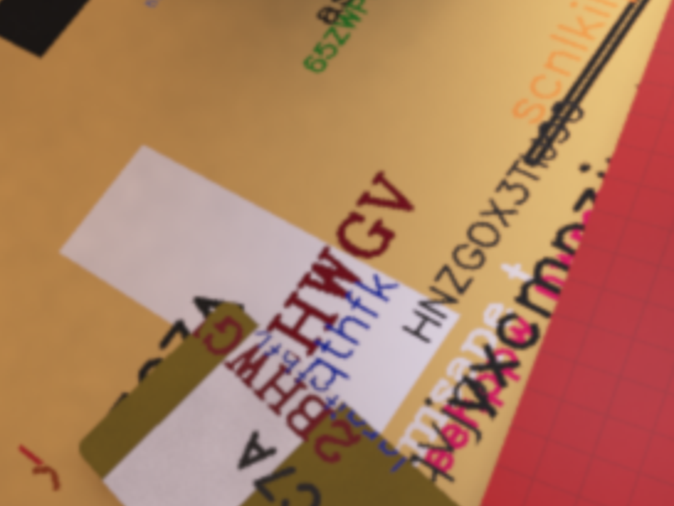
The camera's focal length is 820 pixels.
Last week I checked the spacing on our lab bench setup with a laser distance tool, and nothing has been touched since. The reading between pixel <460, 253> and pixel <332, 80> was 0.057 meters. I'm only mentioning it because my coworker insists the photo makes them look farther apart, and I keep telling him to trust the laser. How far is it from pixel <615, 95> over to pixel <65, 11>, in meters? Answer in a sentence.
It comes to 0.146 meters.
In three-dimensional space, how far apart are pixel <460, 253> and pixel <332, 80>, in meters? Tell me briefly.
Based on your figure, 0.057 meters.
